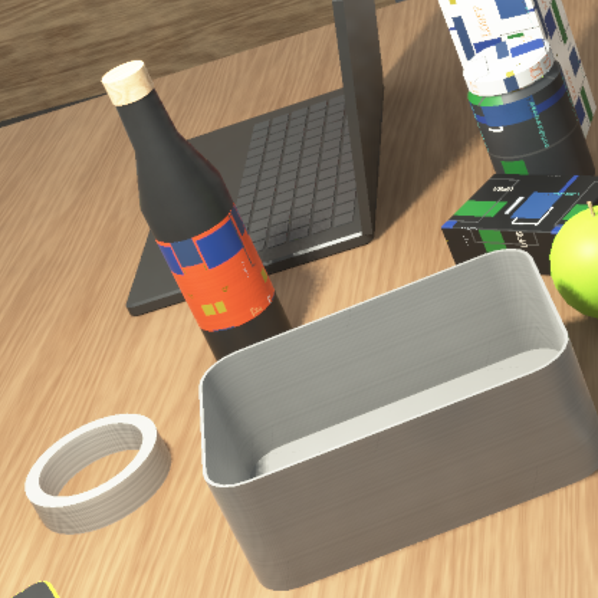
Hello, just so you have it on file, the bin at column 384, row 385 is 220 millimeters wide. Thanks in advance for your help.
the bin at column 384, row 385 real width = 220 millimeters.
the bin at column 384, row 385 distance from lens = 1054 millimeters.
